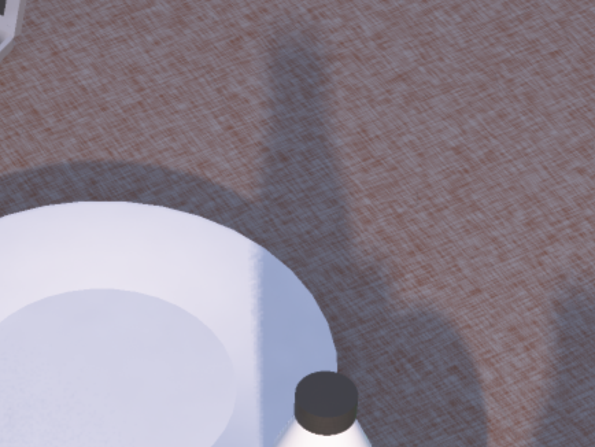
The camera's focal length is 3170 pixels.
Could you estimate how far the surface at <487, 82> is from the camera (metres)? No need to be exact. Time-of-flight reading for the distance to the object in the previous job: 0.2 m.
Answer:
around 1.9 m
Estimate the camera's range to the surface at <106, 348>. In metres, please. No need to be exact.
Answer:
around 1.7 m
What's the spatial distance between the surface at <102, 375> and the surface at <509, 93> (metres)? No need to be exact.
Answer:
around 0.3 m
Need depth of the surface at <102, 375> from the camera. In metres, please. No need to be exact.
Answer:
around 1.7 m
